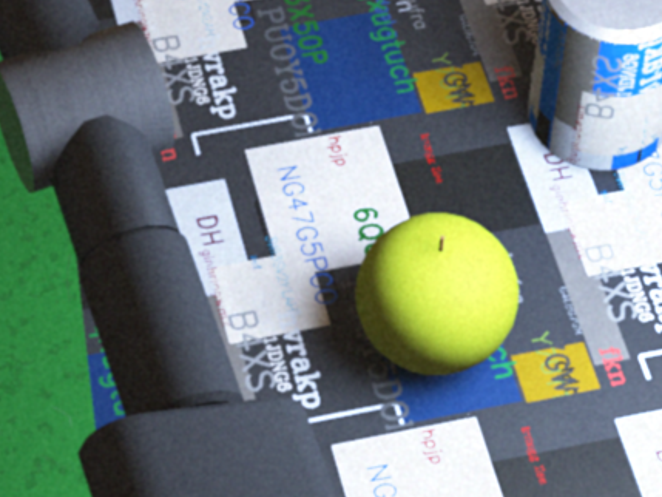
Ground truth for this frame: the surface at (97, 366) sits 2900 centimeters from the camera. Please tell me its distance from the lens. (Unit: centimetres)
Roughly 134.7 centimeters. The 2900 centimeters figure must have the wrong number or unit.
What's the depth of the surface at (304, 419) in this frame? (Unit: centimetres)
108 centimeters
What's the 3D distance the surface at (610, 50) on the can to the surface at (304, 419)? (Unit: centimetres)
34.3 centimeters
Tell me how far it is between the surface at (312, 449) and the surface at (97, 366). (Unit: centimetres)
29.5 centimeters
